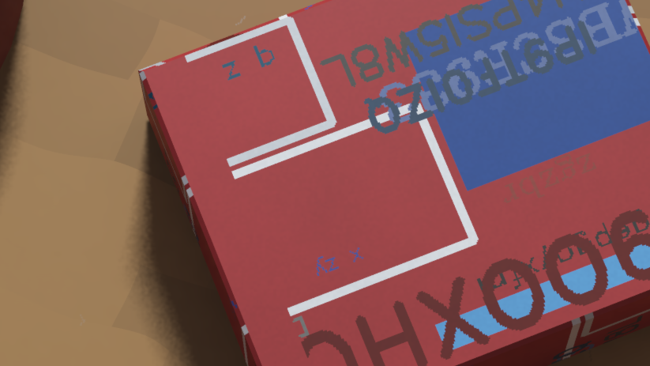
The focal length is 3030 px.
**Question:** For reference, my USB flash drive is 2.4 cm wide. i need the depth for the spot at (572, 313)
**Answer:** Approximately 51.7 cm.

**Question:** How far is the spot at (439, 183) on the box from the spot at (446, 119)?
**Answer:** Estimated: 1.2 cm.

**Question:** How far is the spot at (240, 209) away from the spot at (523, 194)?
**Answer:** Around 4.9 cm.

